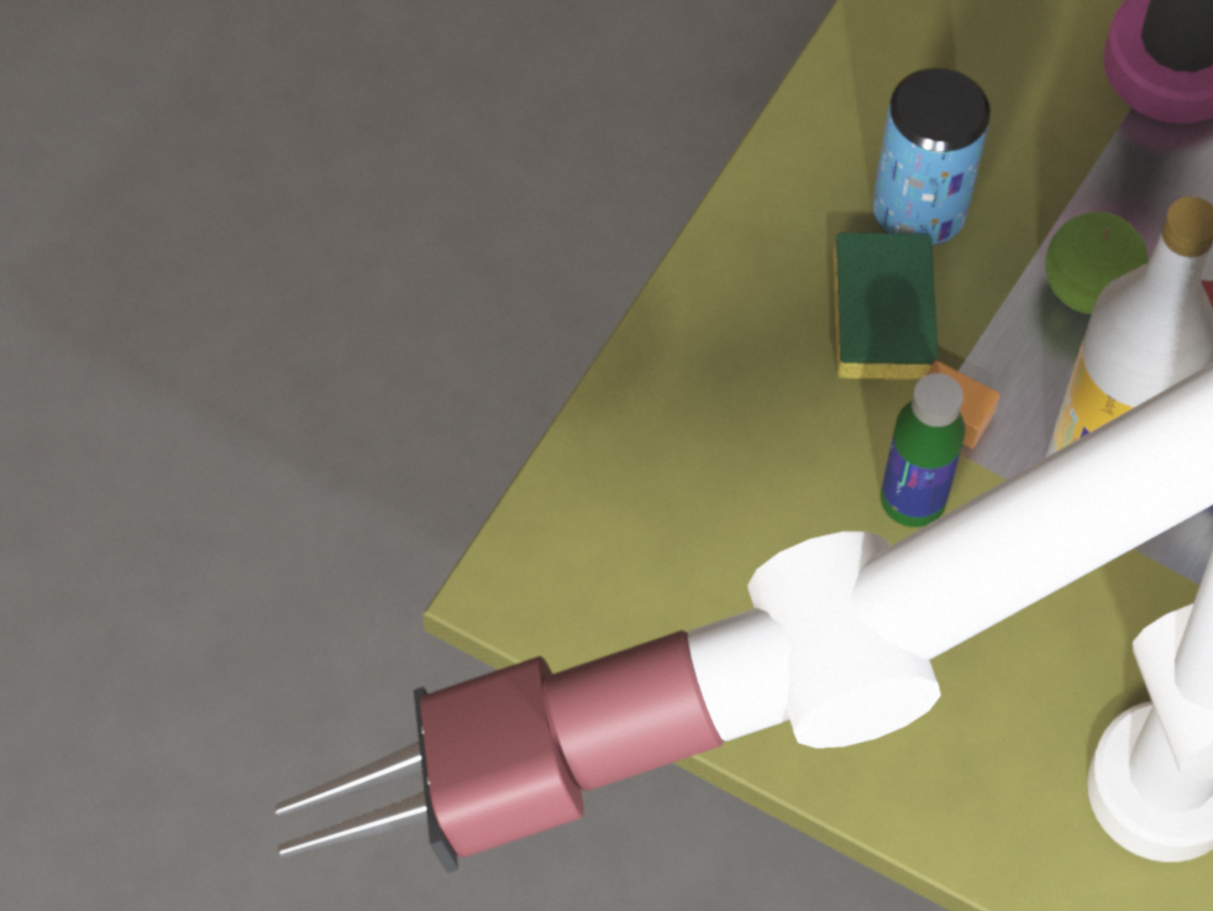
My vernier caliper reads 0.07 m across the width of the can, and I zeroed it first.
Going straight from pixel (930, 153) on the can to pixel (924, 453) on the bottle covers 0.23 m.
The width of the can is 0.07 m.
